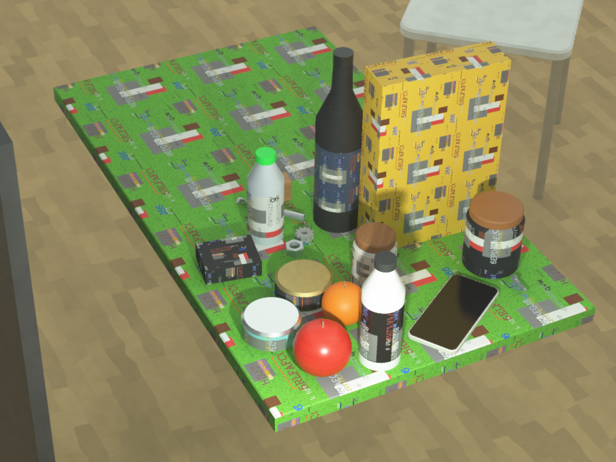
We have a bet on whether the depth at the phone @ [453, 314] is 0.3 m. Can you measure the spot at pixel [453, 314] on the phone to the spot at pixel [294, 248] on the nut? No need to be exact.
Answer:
Roughly 0.3 m
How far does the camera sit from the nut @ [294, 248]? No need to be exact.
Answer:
Roughly 2.2 m
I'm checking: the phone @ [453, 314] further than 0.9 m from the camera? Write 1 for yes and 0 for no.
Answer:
1
